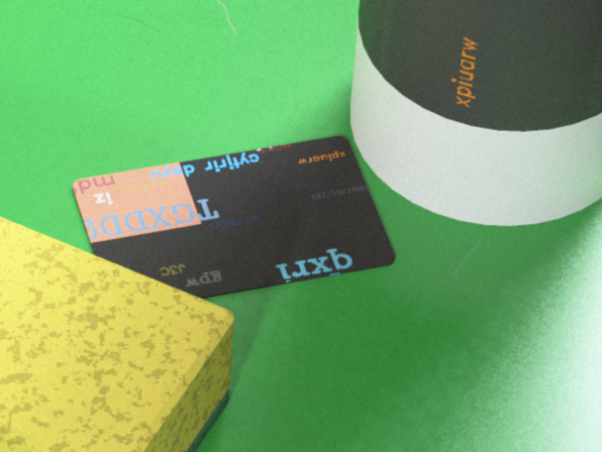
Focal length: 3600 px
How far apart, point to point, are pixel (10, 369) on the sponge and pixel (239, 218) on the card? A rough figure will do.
0.12m
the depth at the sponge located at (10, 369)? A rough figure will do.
0.97m
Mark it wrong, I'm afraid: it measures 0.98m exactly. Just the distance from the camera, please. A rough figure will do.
0.98m
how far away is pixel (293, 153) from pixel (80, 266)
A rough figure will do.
0.11m
